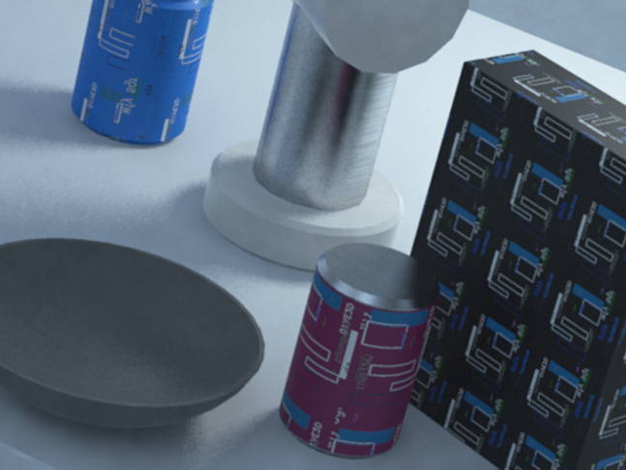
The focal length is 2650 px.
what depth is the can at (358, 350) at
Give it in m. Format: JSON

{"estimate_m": 1.53}

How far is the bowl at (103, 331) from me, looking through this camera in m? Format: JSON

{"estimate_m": 1.63}

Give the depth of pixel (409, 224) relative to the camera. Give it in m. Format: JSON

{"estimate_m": 1.87}

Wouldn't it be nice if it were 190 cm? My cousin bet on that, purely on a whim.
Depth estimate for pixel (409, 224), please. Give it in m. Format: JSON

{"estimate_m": 1.87}

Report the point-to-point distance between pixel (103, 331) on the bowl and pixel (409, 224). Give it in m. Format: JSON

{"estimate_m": 0.32}

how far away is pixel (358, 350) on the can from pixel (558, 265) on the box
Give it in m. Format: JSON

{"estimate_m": 0.13}

